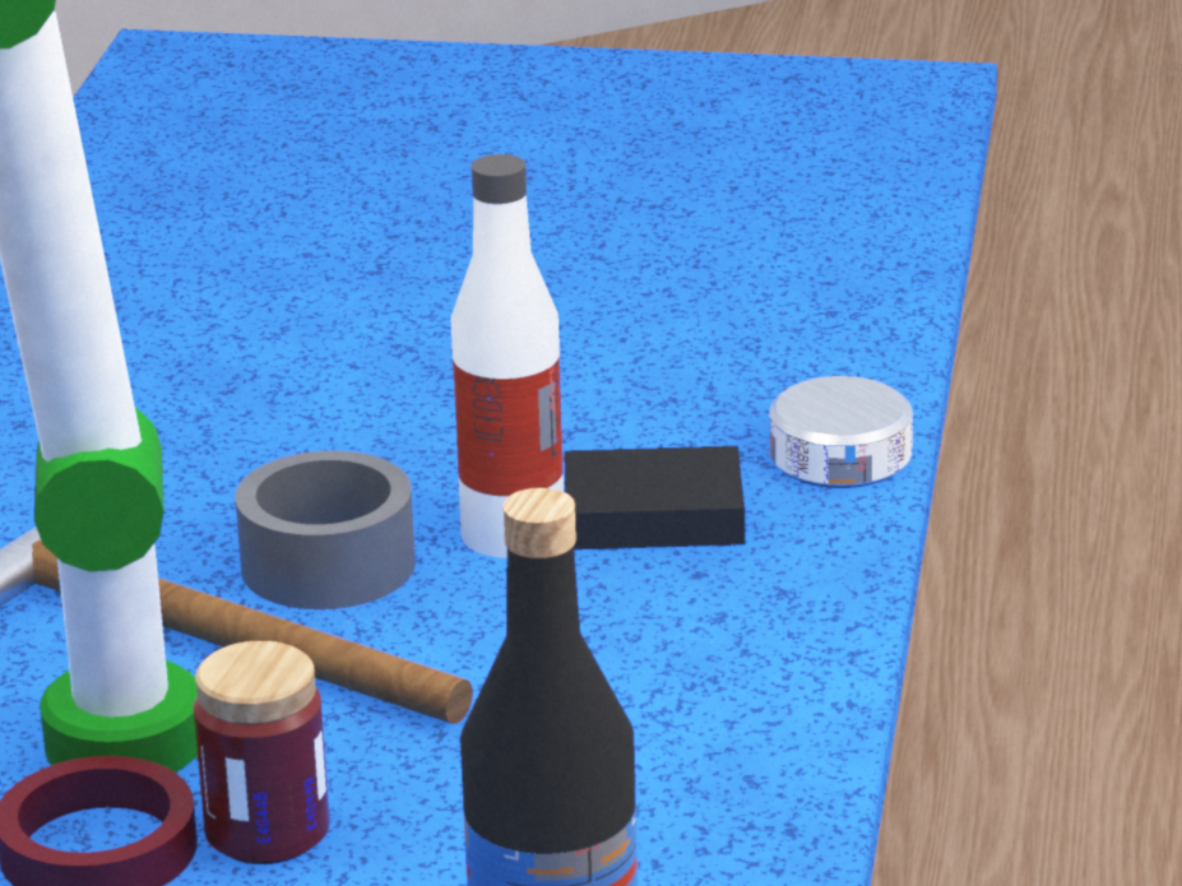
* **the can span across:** 0.08 m
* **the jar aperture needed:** 0.06 m
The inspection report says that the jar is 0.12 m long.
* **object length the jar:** 0.12 m
